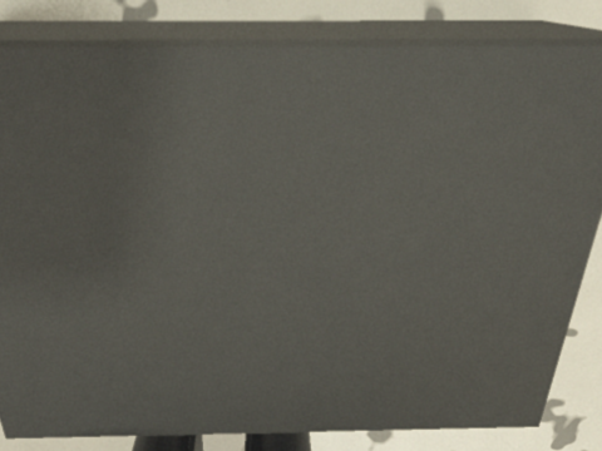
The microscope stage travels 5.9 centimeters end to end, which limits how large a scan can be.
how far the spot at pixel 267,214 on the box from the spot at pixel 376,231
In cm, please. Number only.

1.6

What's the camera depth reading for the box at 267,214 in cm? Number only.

7.4

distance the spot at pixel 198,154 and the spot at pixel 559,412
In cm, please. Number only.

12.1

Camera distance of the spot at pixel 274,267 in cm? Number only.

7.7

